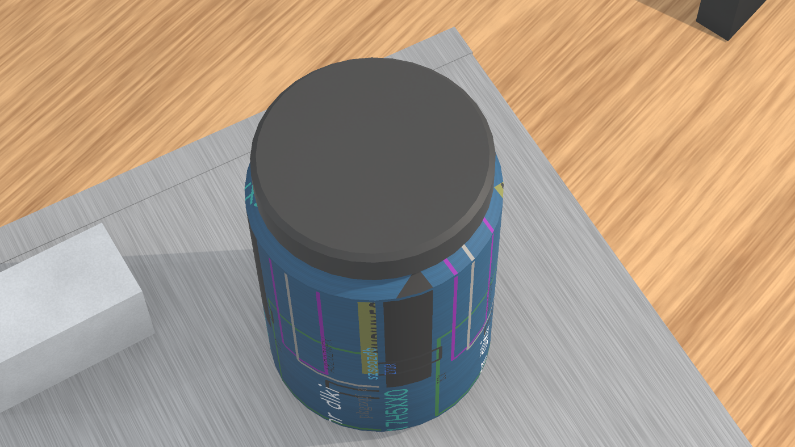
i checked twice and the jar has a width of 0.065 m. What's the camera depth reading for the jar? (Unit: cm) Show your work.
Physical span: about 6.5 cm (as stated)
Edge pixels: (250, 233), (497, 255)
Span in the image = sqrt((497 - 250)^2 + (255 - 233)^2) = 248 px
Focal length: about 1580 px
Depth = focal length * physical span / span in the image = 1580 * 6.5 / 248 = 41.4 cm
